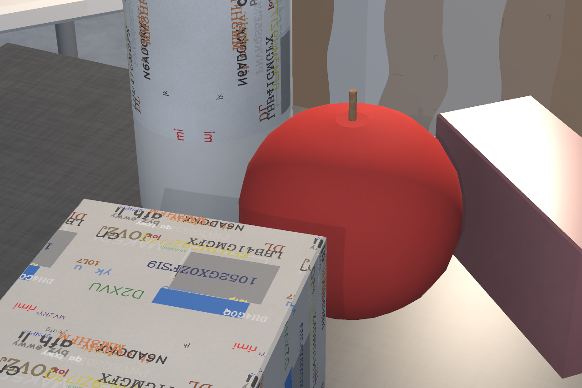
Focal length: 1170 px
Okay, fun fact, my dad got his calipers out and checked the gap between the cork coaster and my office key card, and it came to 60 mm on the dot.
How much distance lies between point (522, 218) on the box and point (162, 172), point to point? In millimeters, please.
approximately 135 mm

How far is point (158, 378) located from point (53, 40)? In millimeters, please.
approximately 2063 mm

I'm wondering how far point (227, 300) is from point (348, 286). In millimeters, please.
approximately 82 mm

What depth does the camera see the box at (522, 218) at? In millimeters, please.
approximately 369 mm

